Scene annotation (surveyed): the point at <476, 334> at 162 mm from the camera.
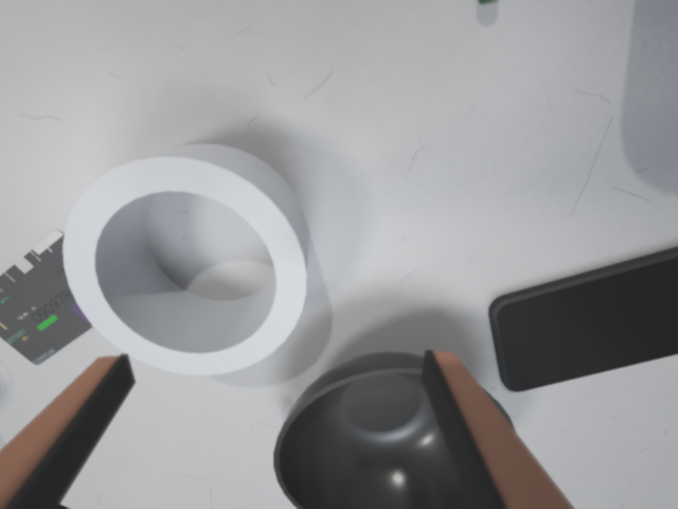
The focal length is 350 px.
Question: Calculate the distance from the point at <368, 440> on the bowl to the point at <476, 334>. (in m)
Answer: 0.076

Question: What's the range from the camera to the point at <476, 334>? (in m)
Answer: 0.162

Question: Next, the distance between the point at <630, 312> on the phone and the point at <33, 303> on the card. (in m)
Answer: 0.25

